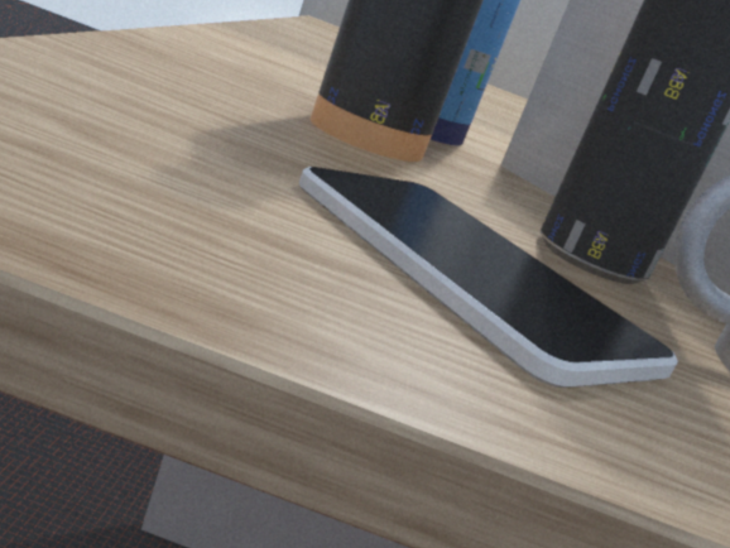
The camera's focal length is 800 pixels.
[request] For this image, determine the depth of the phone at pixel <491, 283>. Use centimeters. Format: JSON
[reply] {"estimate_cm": 26}
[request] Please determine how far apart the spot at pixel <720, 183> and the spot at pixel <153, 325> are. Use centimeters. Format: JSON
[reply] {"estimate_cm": 19.9}
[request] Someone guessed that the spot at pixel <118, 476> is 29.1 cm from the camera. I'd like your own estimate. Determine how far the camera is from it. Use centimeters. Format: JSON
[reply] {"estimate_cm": 140.4}
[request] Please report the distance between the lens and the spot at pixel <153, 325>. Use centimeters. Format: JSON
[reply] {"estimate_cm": 17.8}
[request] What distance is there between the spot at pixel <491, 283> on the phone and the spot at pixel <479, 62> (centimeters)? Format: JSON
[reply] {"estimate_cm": 27.3}
